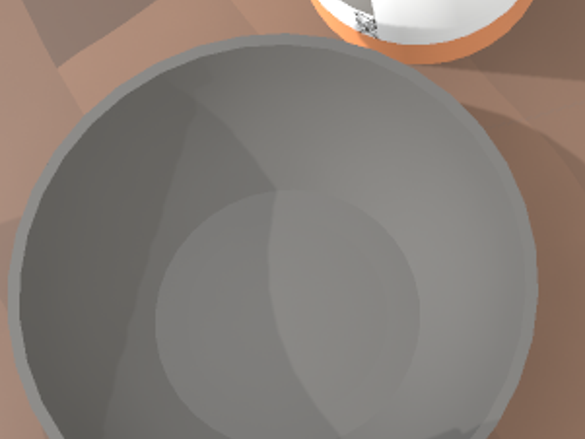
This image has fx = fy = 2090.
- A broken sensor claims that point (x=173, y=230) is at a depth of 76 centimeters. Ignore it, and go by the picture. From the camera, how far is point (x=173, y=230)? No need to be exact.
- 55 centimeters
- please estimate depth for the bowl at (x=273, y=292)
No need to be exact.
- 54 centimeters
